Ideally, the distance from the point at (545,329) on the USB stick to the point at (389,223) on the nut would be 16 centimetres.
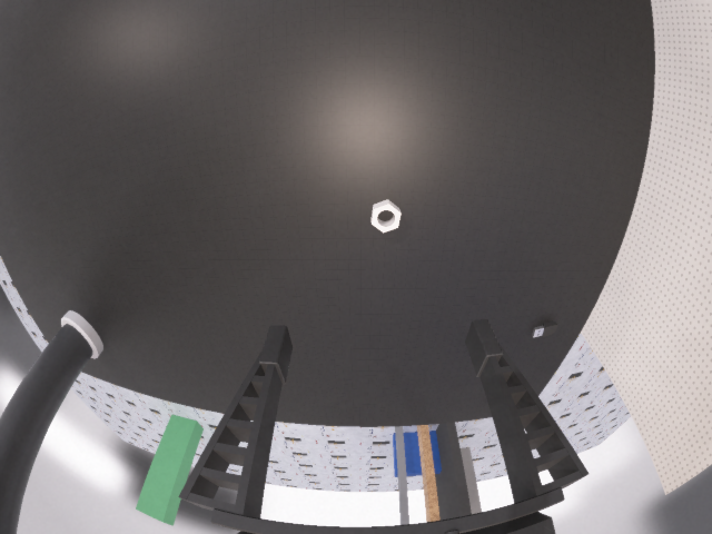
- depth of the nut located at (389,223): 20.2 centimetres
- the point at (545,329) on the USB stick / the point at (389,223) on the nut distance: 21.5 centimetres
